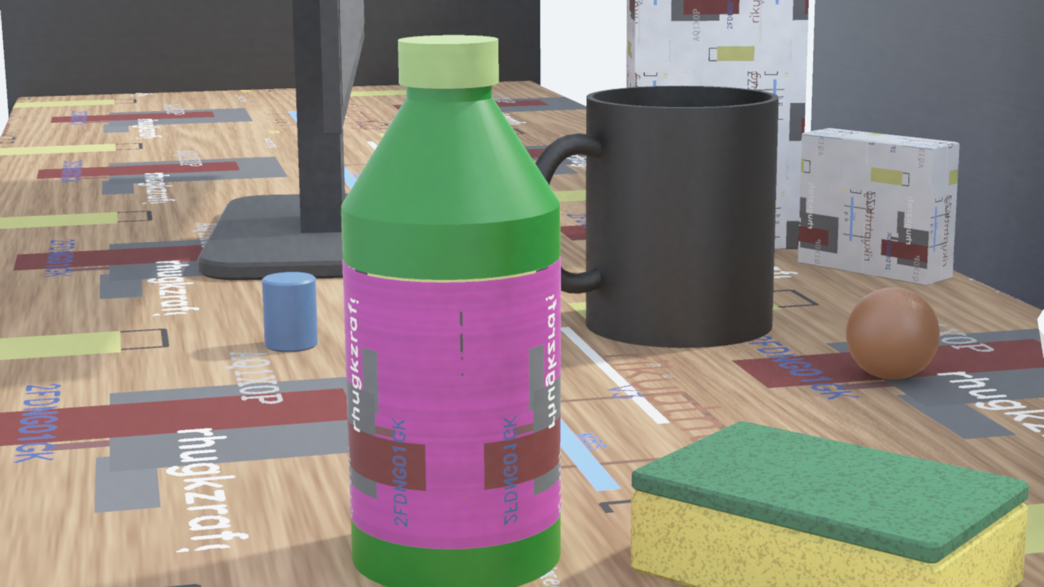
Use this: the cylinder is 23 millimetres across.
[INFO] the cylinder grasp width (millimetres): 23
